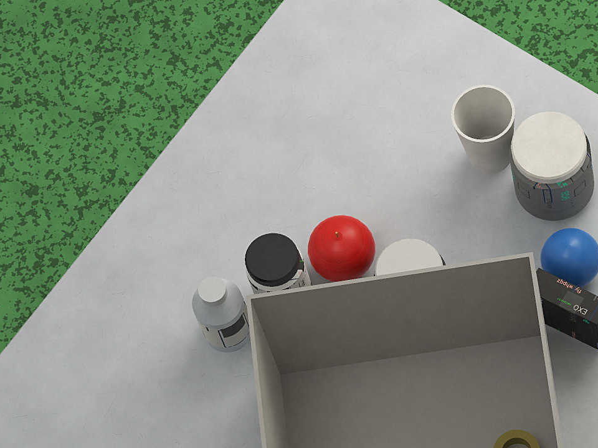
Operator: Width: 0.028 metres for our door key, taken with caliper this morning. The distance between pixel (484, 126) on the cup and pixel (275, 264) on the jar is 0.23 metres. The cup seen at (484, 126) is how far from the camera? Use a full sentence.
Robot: The distance from the camera to the cup seen at (484, 126) is 2.54 metres.
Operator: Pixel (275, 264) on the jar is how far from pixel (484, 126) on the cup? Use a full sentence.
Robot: In the real scene, pixel (484, 126) on the cup and pixel (275, 264) on the jar are separated by 0.23 metres, point to point.
